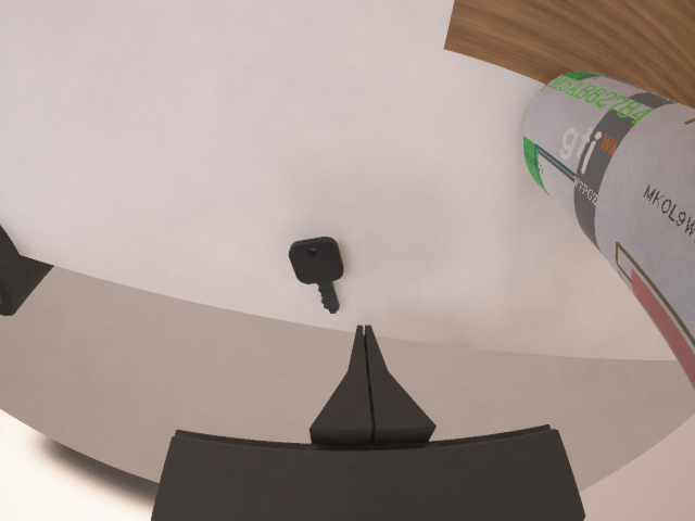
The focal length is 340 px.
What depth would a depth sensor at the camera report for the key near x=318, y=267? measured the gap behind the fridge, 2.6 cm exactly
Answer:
around 14.6 cm
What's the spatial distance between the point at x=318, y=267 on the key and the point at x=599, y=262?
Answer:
around 14.5 cm
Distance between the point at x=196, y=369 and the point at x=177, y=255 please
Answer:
around 144.8 cm
